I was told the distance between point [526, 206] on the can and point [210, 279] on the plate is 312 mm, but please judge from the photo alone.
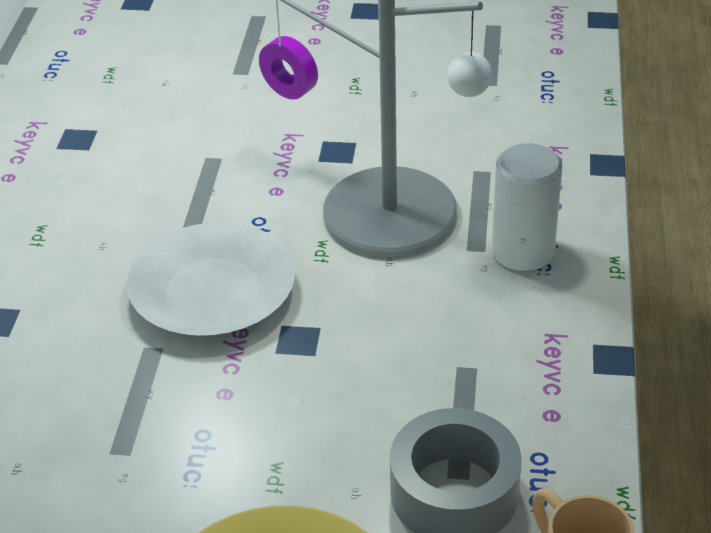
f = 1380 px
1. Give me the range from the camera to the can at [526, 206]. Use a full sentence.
The camera sees the can at [526, 206] at a depth of 1363 mm.
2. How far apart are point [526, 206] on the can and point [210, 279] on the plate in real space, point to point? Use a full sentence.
The vector from point [526, 206] on the can to point [210, 279] on the plate has a length of 334 mm.
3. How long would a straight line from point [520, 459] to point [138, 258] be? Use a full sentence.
Point [520, 459] and point [138, 258] are 474 mm apart.
